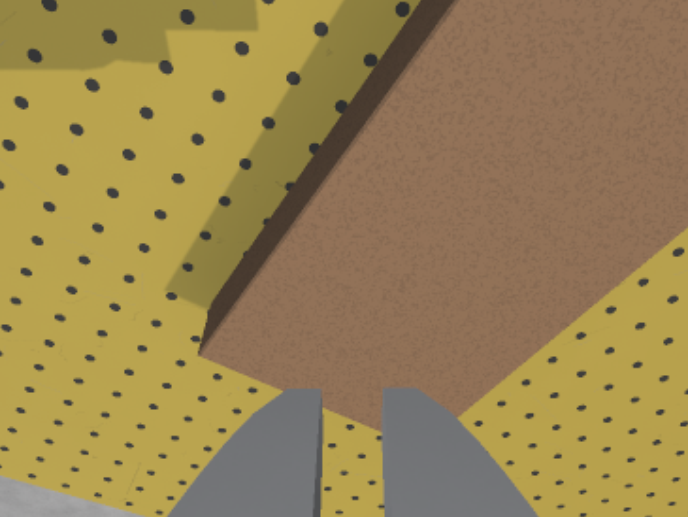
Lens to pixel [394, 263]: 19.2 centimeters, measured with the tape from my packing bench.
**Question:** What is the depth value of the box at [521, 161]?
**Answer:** 17 centimeters.

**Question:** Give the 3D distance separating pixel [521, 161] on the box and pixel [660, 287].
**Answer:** 10.2 centimeters.

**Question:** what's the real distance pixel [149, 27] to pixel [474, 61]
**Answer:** 9 centimeters.

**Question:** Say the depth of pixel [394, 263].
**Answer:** 19.2 centimeters.

